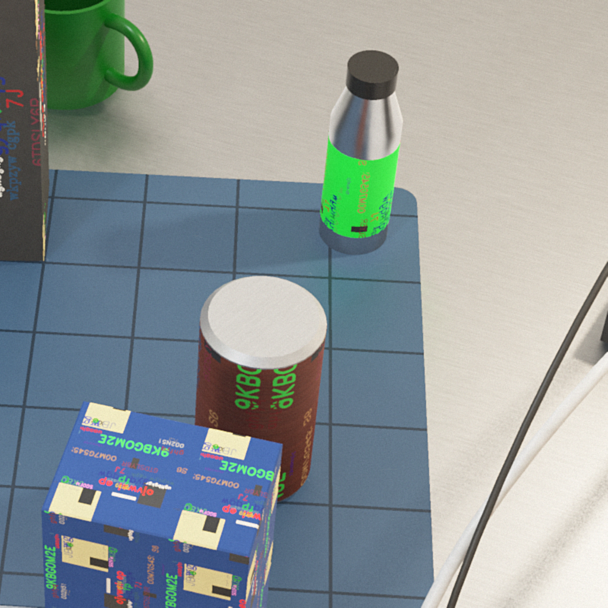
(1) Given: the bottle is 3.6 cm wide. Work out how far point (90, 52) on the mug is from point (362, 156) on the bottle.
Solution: 18.8 cm
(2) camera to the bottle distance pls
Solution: 101.9 cm
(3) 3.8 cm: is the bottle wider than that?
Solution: No
